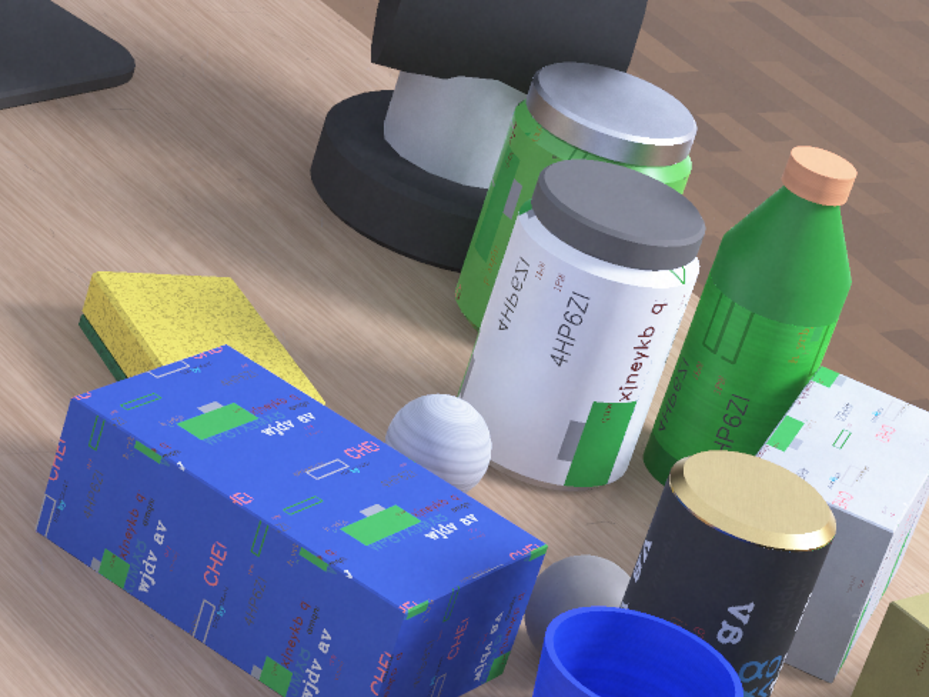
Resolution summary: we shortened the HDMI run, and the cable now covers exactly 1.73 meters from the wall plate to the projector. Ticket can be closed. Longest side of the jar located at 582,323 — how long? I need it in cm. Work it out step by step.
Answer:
Distance: about 153.8 cm
Opposite edges: (527, 481), (633, 170)
Span in pixels = sqrt((633 - 527)^2 + (481 - 170)^2) = 329 px
Focal length: about 3550 px
True span = distance * span in pixels / focal length = 153.8 * 329 / 3550 = 14.3 cm
